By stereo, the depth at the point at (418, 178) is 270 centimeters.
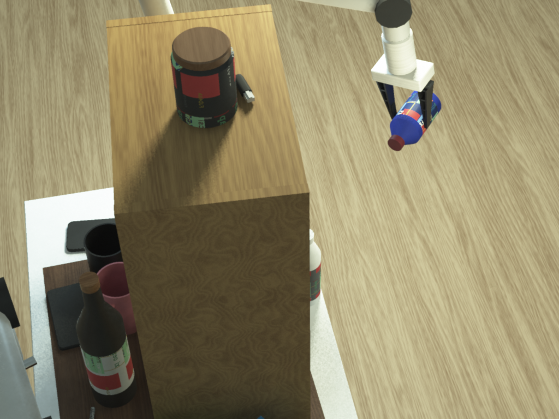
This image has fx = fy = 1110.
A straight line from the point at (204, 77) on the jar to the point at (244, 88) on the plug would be 10 centimeters long.
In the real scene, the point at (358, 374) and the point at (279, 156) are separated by 112 centimeters, point to point.
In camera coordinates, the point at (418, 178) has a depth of 270 centimeters.
